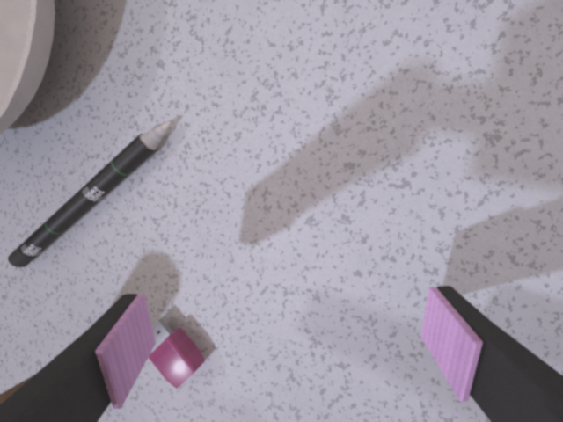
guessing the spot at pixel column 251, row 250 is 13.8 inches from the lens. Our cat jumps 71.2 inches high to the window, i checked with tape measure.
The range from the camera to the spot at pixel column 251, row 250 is 5.1 inches.
